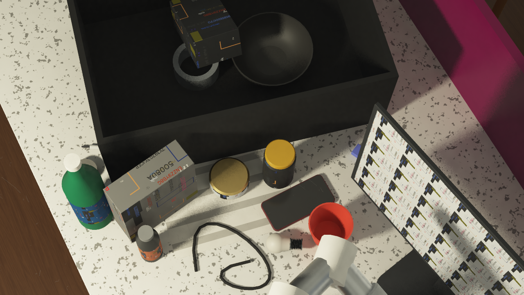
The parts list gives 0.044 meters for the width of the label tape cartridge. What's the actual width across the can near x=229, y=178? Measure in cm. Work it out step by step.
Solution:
Depth ≈ 196.7 cm
Edge pixels: (208, 178), (249, 178)
Size in the image = 249 − 208 = 41 px
Focal length ≈ 950 px
Real size = depth × size in the image / focal length = 196.7 × 41 / 950 = 8.5 cm
